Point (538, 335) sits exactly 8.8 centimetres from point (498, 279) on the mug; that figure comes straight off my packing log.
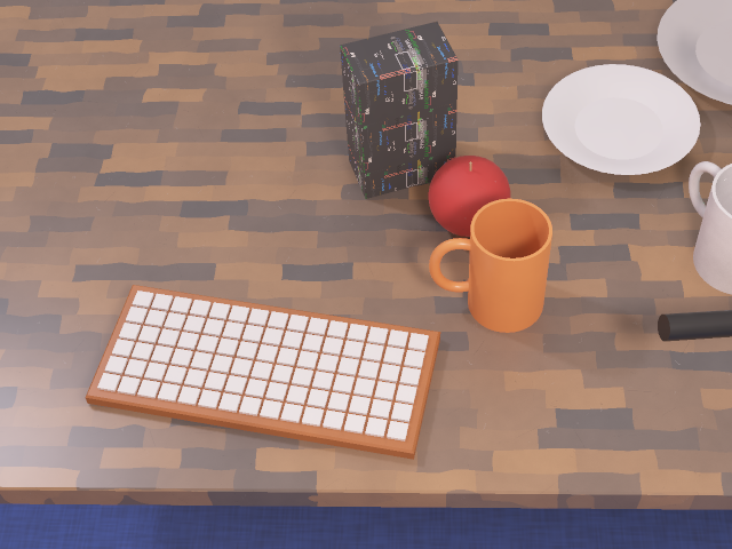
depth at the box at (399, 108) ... 113.5 centimetres
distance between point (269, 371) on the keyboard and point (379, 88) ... 27.8 centimetres
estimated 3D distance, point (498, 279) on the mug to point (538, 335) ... 8.8 centimetres
